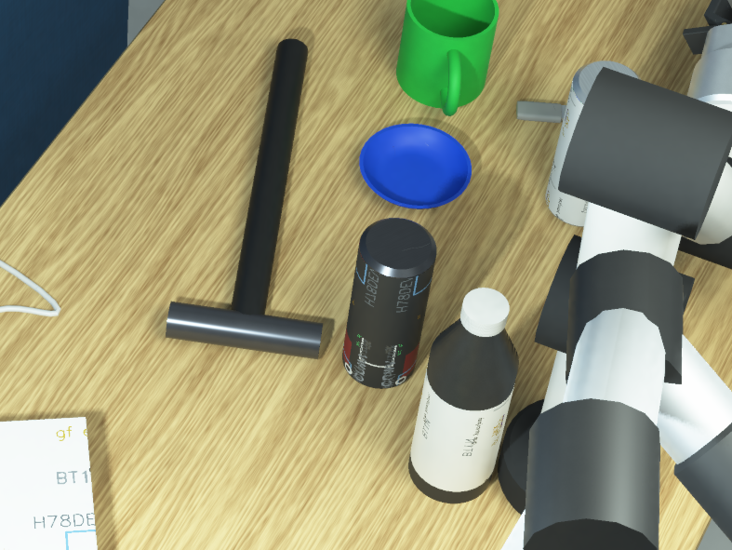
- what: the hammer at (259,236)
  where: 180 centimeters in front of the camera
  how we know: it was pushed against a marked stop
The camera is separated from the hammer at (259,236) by 180 centimeters.
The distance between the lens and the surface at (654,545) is 110.5 centimeters.
